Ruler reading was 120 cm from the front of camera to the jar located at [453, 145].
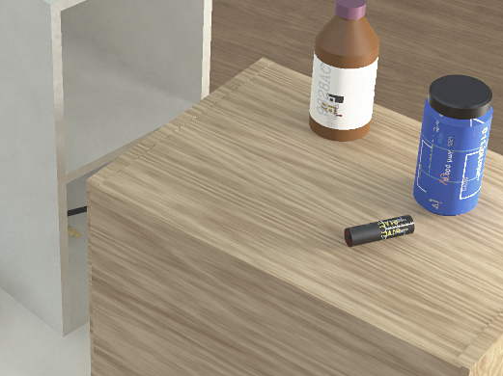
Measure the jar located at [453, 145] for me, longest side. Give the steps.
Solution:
Distance ≈ 120.0 cm (your figure)
Endpoints: (444, 215), (462, 75)
Apparent span = sqrt((462 - 444)^2 + (215 - 75)^2) = 141 px
Focal length ≈ 1510 px
Physical span = distance * apparent span / focal length = 120.0 * 141 / 1510 = 11.2 cm
